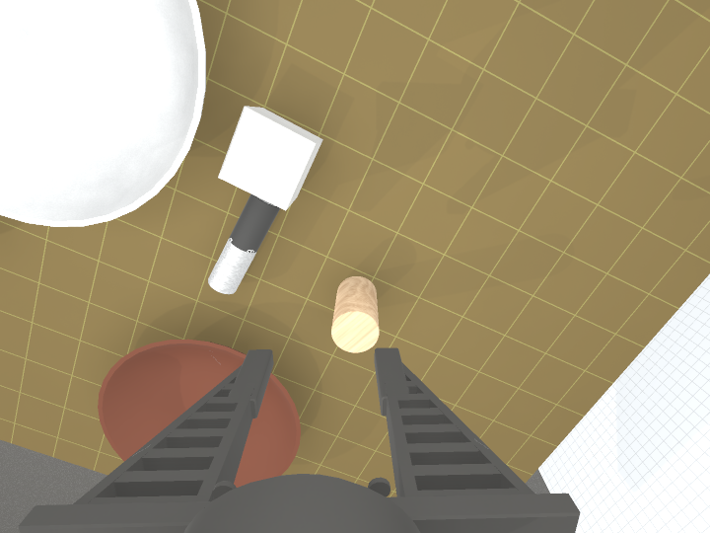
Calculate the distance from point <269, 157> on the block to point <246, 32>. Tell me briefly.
~72 mm
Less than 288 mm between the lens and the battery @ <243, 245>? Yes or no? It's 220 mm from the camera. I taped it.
Yes.
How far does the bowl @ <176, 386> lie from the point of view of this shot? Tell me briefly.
275 mm.
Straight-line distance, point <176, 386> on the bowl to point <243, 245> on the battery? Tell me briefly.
It comes to 130 mm.
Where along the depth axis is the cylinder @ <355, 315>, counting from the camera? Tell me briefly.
It's 201 mm away.
